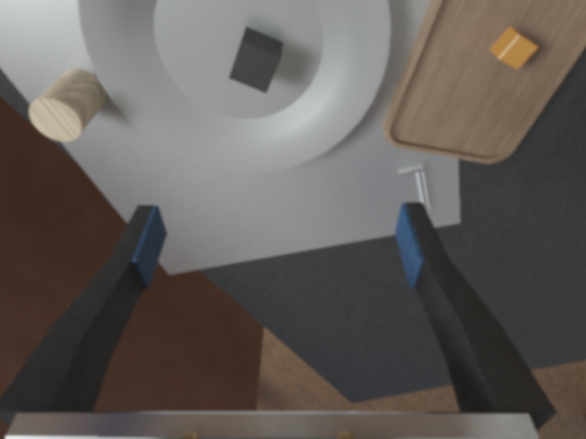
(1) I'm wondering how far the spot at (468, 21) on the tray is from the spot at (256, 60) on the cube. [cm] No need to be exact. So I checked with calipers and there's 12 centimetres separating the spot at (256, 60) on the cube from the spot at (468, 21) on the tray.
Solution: 12 centimetres
